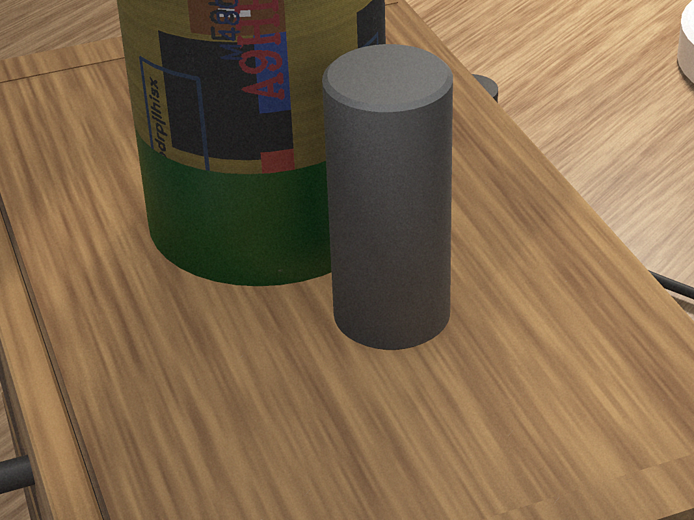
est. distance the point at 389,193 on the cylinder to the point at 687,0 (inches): 31.3
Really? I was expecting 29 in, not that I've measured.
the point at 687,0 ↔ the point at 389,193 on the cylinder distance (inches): 31.3
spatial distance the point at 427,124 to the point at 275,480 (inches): 3.9
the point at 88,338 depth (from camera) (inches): 16.7
